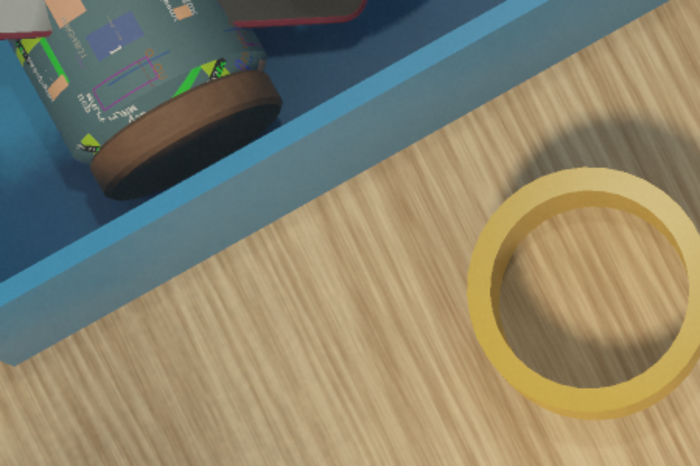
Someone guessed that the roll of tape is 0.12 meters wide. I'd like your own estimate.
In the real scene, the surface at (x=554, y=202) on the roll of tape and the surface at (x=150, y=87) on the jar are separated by 0.16 meters, point to point.
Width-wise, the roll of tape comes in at 0.1 meters.
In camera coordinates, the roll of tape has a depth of 1.32 meters.
